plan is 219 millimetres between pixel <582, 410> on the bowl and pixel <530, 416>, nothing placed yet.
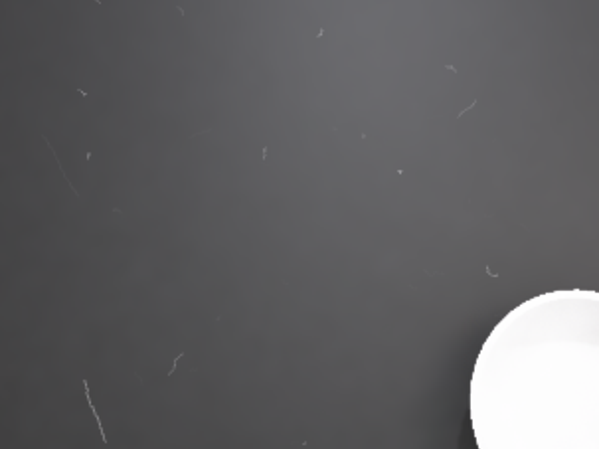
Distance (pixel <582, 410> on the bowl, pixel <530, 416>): 22 millimetres.
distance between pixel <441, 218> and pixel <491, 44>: 91 millimetres.
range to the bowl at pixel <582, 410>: 182 millimetres.
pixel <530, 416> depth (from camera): 183 millimetres.
